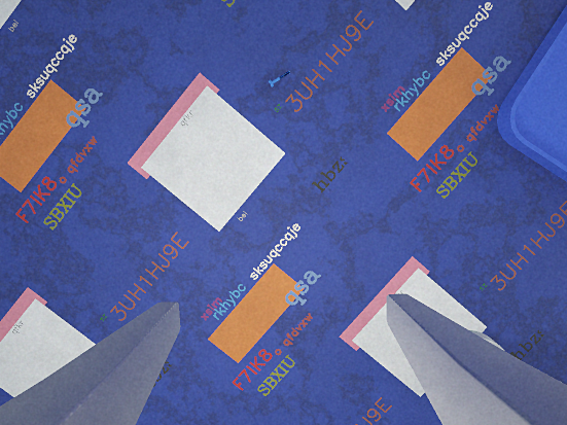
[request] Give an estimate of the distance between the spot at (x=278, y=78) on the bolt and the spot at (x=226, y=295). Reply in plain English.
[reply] Straight-line distance, the spot at (x=278, y=78) on the bolt to the spot at (x=226, y=295): 244 mm.
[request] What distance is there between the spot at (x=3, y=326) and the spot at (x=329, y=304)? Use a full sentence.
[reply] The 3D distance between the spot at (x=3, y=326) and the spot at (x=329, y=304) comes to 371 mm.
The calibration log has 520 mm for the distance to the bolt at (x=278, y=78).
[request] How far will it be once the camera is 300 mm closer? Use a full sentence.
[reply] It works out to 220 mm.
